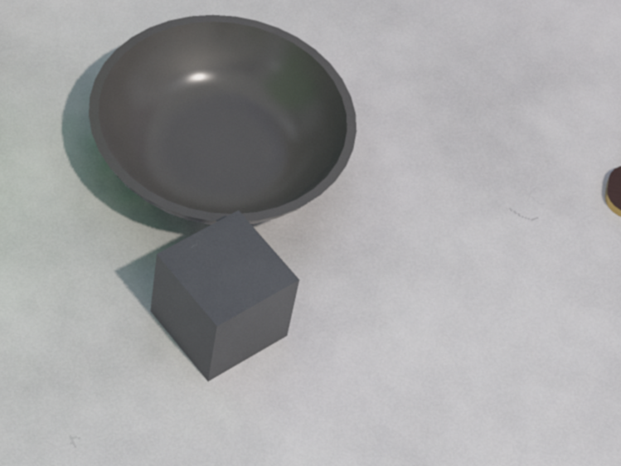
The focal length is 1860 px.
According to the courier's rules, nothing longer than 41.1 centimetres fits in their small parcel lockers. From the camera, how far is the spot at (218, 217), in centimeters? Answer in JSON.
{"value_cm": 54.6}
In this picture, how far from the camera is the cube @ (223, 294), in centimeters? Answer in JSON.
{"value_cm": 52}
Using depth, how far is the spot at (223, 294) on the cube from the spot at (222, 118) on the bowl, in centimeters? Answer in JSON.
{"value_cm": 8.9}
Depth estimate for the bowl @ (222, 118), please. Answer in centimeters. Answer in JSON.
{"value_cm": 59.1}
